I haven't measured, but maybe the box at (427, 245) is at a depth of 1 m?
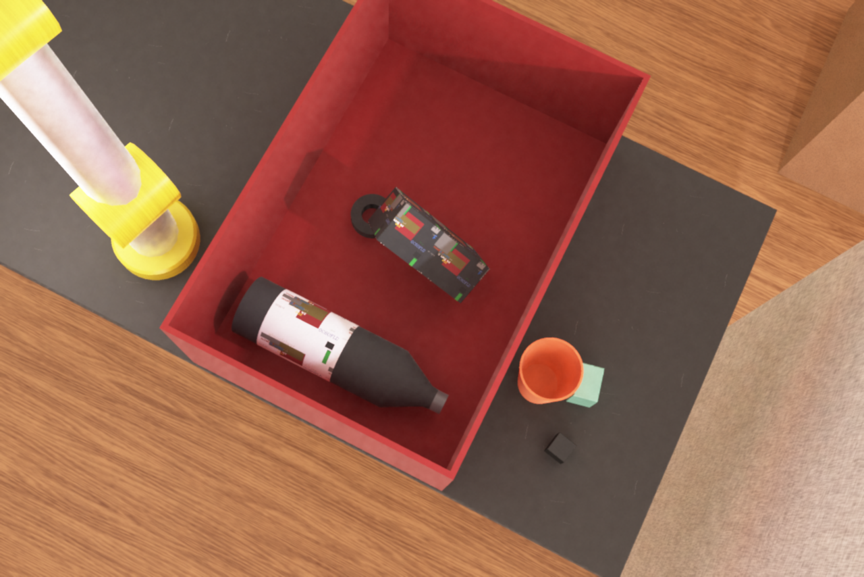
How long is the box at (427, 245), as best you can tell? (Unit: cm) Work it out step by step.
Depth ≈ 132.9 cm
Endpoints: (379, 207), (476, 284)
Span in the image = √((476 − 379)² + (284 − 207)²) = 124 px
Focal length ≈ 950 px
Real span = depth × span in the image / focal length = 132.9 × 124 / 950 = 17.3 cm
